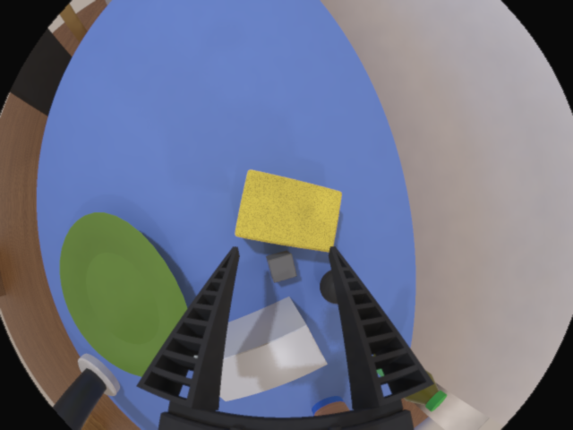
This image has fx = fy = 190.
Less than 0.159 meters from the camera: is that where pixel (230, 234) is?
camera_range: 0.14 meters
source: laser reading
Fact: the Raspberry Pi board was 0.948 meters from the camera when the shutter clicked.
Yes
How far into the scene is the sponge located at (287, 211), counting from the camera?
0.121 meters
